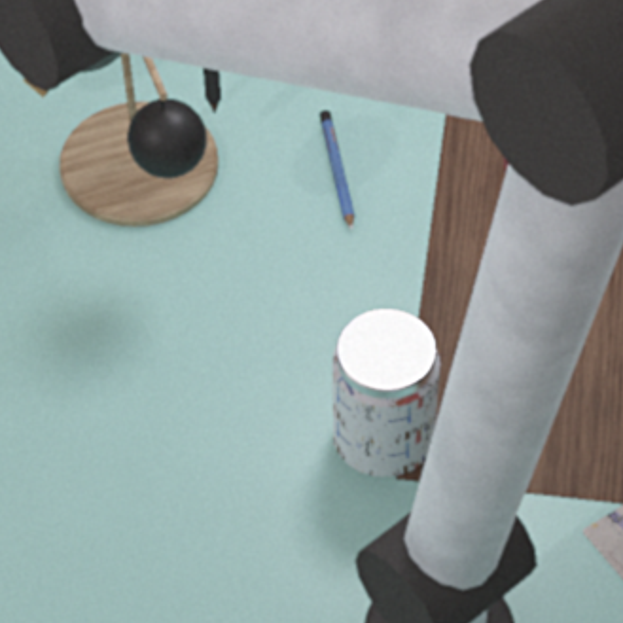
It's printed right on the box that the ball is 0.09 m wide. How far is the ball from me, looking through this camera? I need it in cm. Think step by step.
True span ≈ 9.0 cm, as given
Edge pixels: (127, 138), (207, 138)
Apparent span = 207 - 127 = 80 px
Focal length ≈ 1940 px
Depth = focal length * true span / apparent span = 1940 * 9.0 / 80 = 218.2 cm
